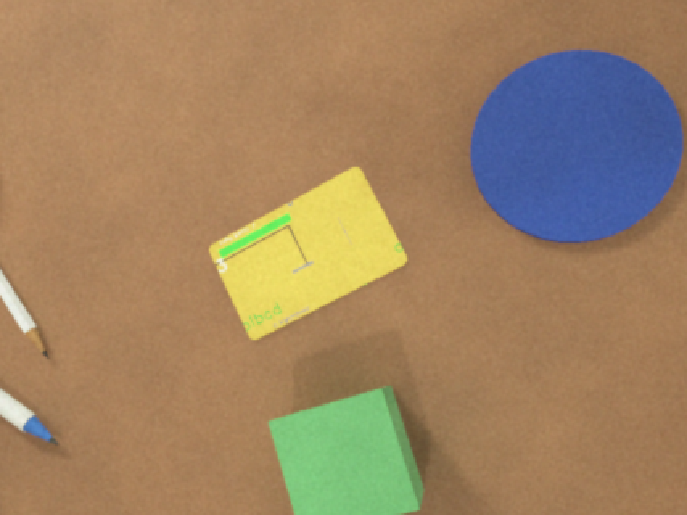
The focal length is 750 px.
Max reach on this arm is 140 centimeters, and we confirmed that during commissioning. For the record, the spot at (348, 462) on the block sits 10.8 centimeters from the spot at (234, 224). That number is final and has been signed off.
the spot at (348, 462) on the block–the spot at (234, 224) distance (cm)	10.8
